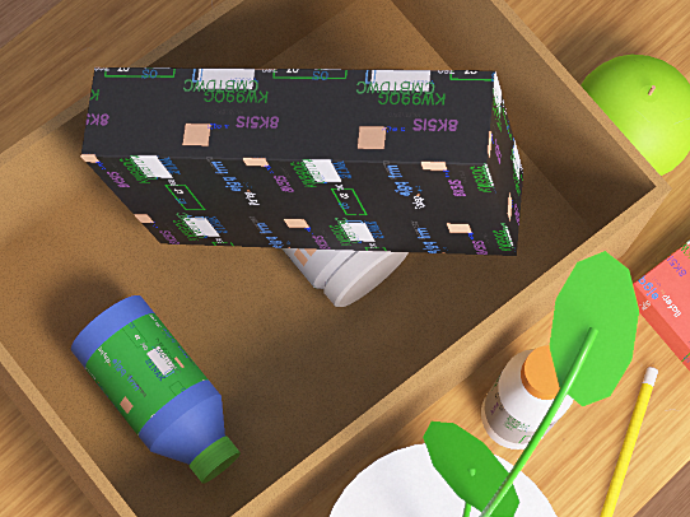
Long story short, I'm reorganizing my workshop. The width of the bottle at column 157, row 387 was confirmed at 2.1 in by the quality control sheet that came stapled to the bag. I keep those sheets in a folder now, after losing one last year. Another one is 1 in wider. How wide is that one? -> 3.1 in
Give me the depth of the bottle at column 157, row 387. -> 39.4 in
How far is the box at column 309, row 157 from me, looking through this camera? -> 34.9 in
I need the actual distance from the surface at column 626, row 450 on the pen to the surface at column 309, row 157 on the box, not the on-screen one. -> 12.4 in
